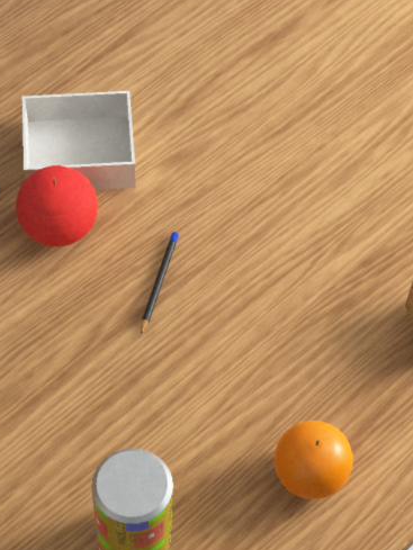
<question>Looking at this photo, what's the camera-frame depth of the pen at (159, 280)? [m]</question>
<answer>around 1.38 m</answer>
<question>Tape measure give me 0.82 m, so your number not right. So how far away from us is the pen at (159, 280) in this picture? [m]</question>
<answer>0.82 m</answer>
